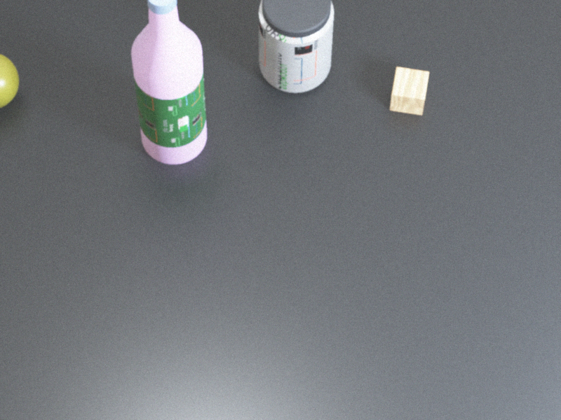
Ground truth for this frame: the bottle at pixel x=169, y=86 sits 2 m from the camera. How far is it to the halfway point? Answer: 1 m
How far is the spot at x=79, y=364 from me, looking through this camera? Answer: approximately 2.05 m
